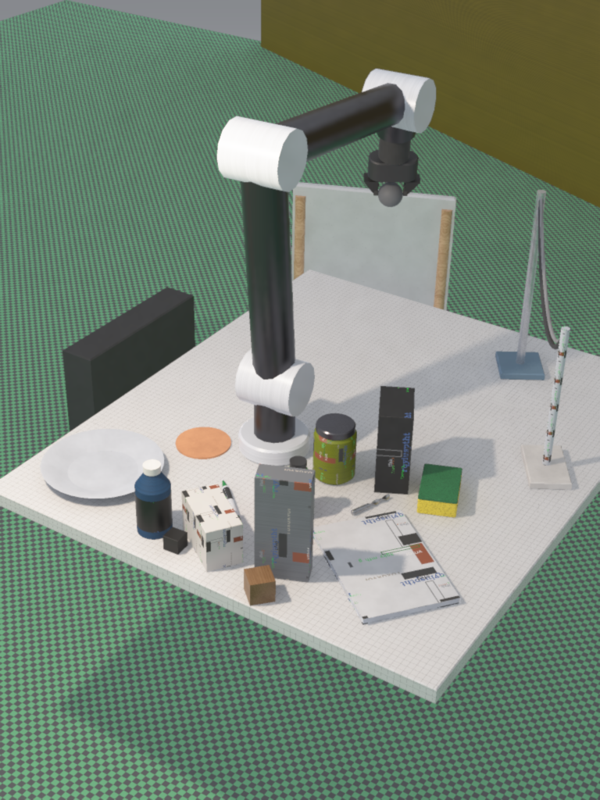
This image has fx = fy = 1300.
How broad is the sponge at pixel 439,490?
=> 0.07 m
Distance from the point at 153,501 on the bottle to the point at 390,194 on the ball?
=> 0.84 m
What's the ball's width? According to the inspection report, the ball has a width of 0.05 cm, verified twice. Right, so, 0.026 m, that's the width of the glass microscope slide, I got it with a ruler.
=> It looks closer to 0.05 m, so I'd double-check that 0.05 cm.
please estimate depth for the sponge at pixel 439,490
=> 2.29 m
